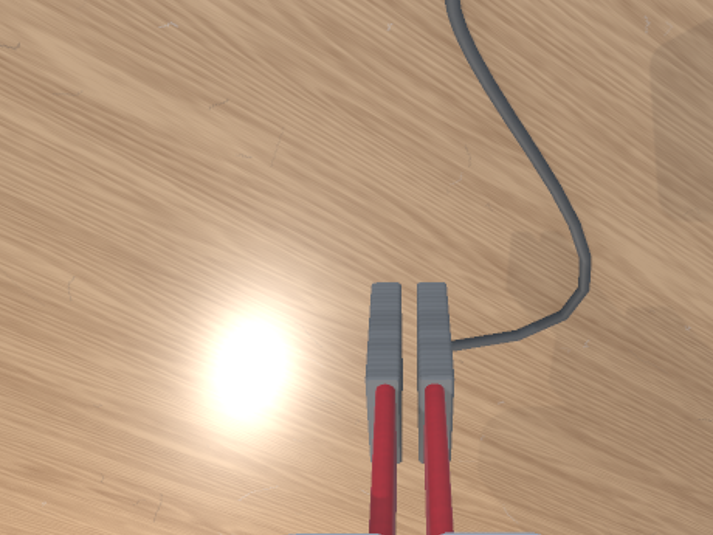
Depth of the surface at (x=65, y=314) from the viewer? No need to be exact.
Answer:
Approximately 30 centimeters.
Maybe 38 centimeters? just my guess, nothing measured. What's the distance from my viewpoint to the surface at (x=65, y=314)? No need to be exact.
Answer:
Approximately 30 centimeters.
